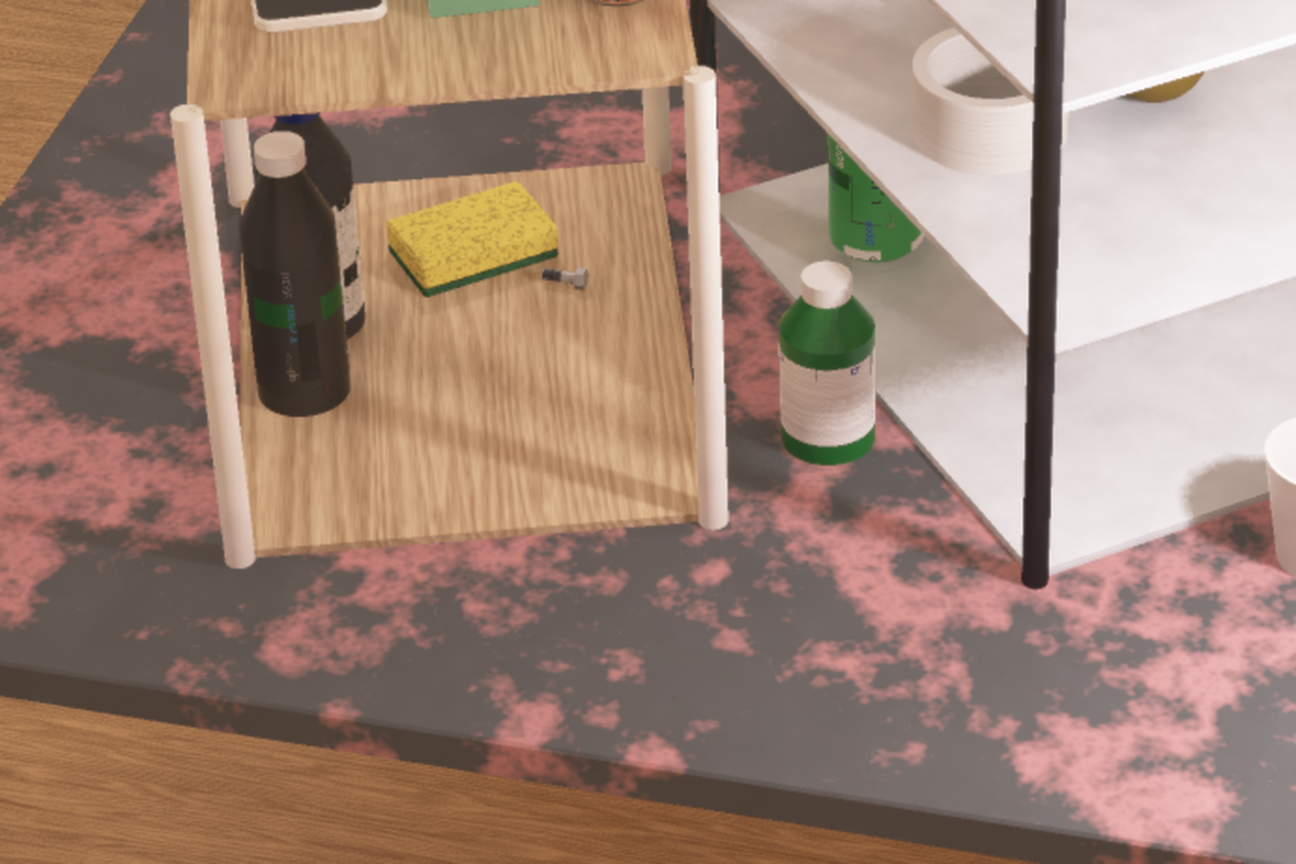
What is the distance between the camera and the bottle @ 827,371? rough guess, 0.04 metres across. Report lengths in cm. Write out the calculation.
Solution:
Real span ≈ 5.6 cm
Opposite edges: (780, 363), (874, 363)
Span in the image = 874 − 780 = 94 px
Focal length ≈ 3840 px
Distance from the camera = focal length × real span ÷ span in the image = 3840 × 5.6 ÷ 94 = 228.8 cm
